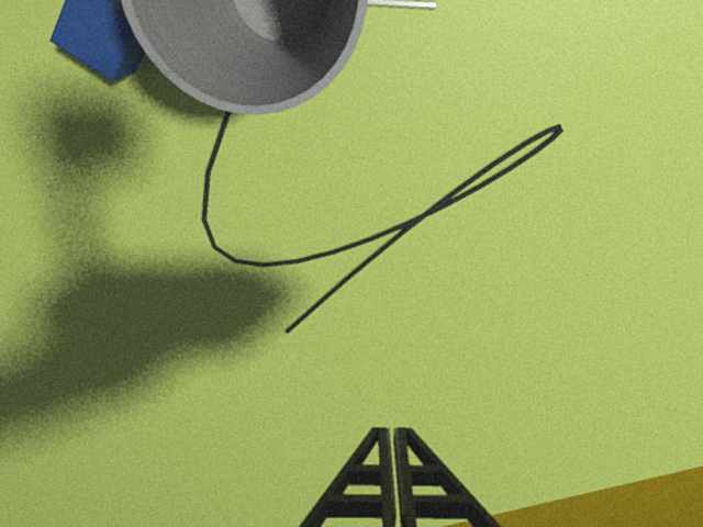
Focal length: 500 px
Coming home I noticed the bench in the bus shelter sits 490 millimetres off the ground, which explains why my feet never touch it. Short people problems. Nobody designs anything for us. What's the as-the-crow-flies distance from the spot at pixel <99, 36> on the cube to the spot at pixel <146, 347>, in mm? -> 207
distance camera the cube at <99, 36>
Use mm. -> 228
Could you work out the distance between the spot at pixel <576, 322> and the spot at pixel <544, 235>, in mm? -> 73
